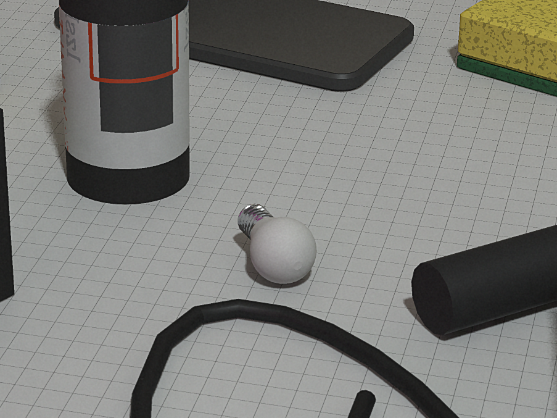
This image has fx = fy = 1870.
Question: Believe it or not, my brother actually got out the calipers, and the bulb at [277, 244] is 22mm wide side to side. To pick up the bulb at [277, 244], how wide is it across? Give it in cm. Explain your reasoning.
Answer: True span = 2.2 cm (your figure)
So the width is 2.2 cm.
